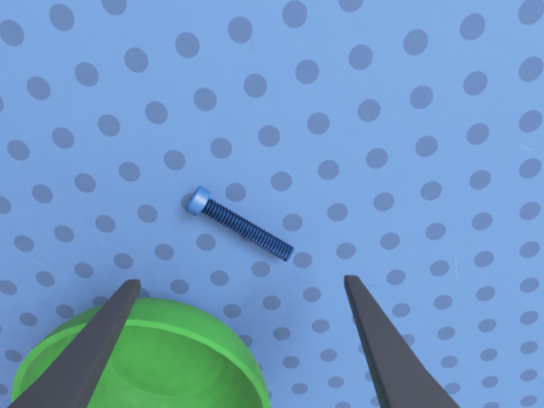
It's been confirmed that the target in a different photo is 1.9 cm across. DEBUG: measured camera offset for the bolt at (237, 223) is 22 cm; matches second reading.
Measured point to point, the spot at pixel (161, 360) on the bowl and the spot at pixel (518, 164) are 24.9 cm apart.
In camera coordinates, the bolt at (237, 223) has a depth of 22 cm.
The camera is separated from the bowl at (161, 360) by 27 cm.
